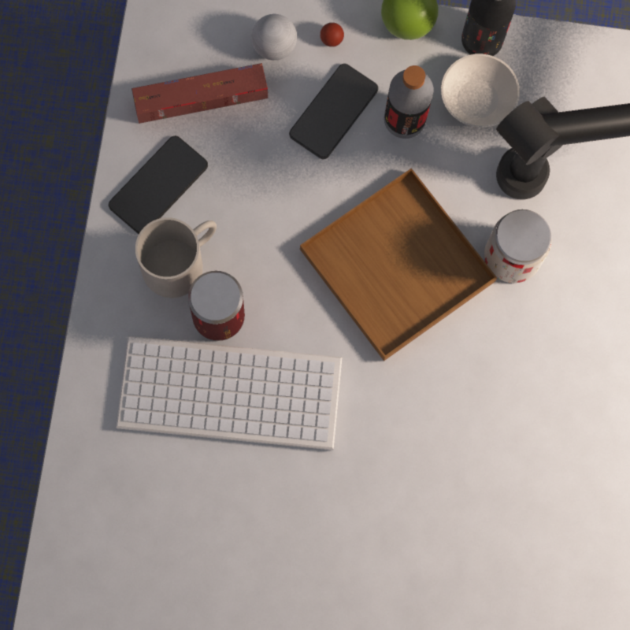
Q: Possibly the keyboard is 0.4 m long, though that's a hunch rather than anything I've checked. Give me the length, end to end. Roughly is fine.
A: 0.3 m.
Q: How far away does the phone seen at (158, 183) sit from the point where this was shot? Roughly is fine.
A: 2.2 m.
